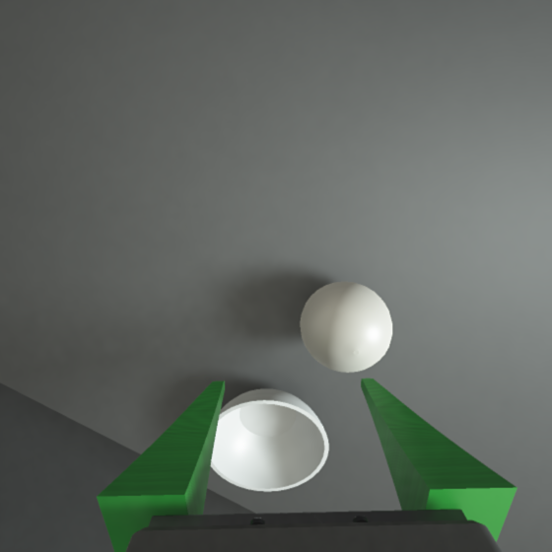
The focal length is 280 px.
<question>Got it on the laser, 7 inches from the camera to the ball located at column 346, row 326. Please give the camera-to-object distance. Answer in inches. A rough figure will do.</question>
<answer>7 inches</answer>
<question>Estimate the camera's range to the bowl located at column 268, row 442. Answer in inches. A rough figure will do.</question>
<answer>~11 inches</answer>
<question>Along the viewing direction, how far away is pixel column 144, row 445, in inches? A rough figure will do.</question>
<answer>~12 inches</answer>
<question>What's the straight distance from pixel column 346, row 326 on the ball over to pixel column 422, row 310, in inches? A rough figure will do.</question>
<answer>~4 inches</answer>
